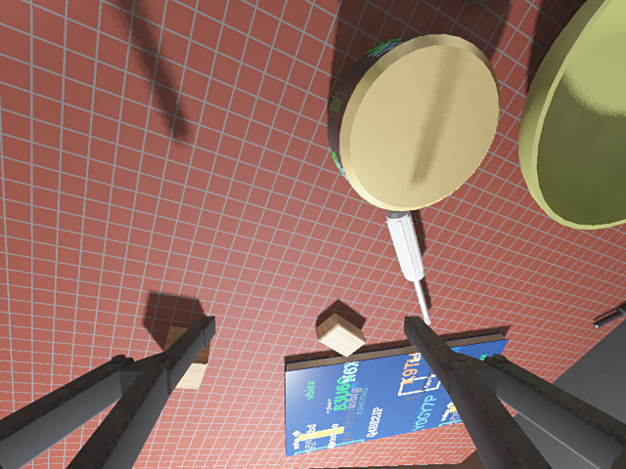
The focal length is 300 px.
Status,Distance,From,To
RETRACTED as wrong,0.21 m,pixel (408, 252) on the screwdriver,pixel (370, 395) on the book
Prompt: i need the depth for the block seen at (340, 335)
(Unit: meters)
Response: 0.246 m

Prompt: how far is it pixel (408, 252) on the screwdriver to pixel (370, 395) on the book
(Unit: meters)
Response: 0.18 m

